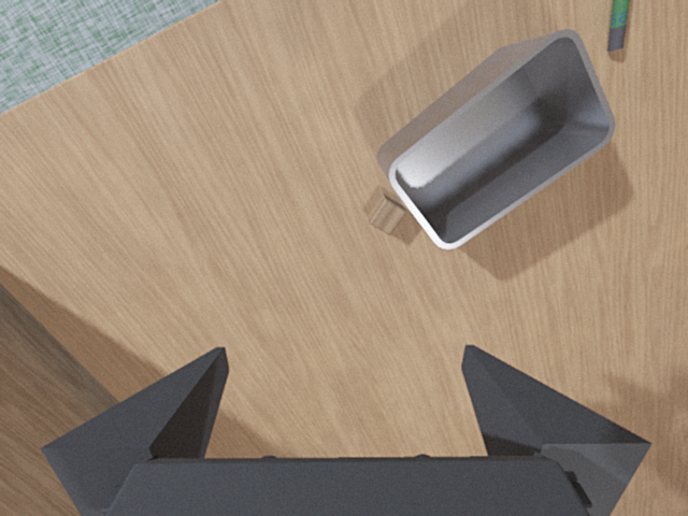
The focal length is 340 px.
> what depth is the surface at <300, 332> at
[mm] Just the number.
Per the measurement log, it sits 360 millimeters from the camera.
360
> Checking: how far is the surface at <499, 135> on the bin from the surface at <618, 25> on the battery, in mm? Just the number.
101
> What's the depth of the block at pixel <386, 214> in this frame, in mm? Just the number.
284
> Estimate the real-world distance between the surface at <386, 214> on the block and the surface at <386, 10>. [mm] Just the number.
146
